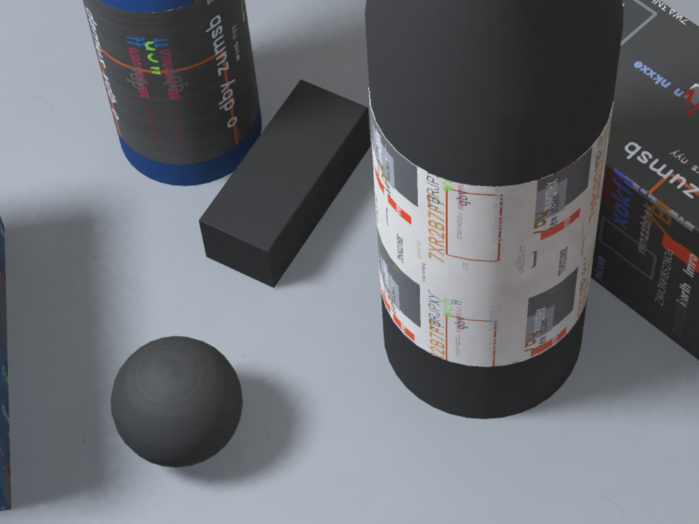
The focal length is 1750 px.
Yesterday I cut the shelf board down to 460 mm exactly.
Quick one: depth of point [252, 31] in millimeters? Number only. 758
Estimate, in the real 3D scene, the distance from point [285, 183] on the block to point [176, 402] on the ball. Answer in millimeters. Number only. 112
